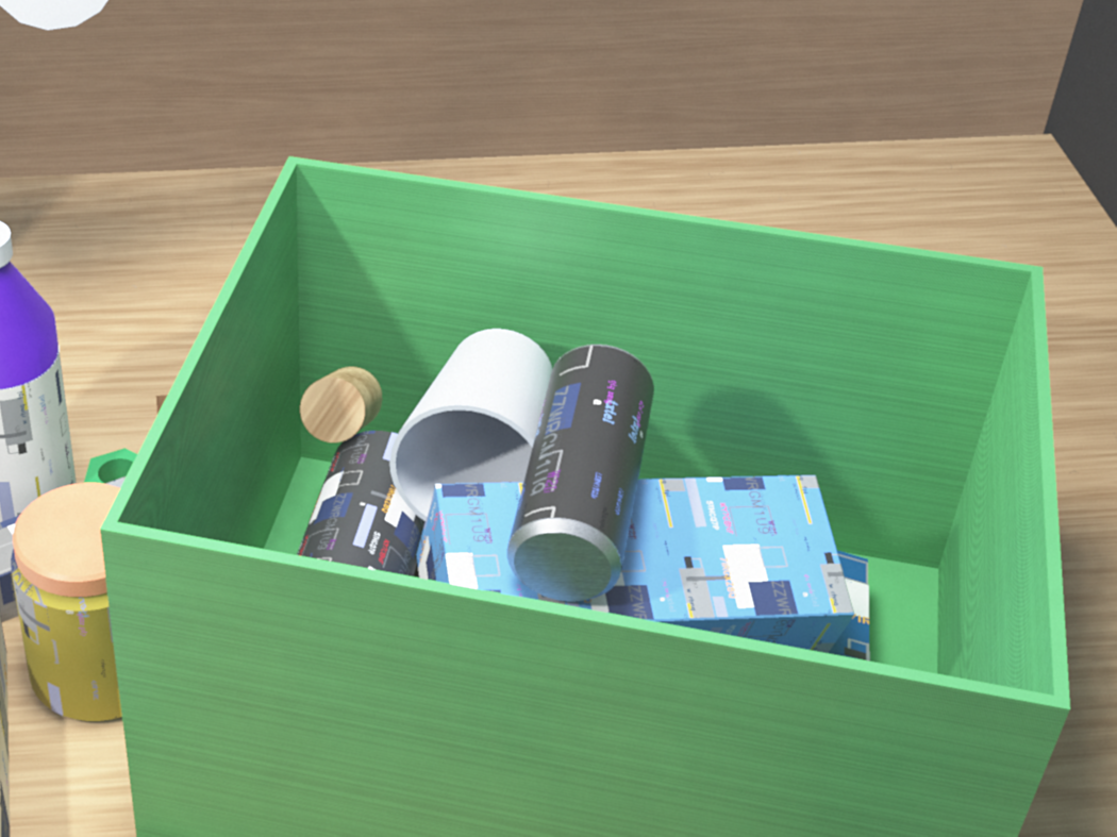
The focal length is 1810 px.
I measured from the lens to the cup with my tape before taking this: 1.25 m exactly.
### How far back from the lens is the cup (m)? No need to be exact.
1.25 m

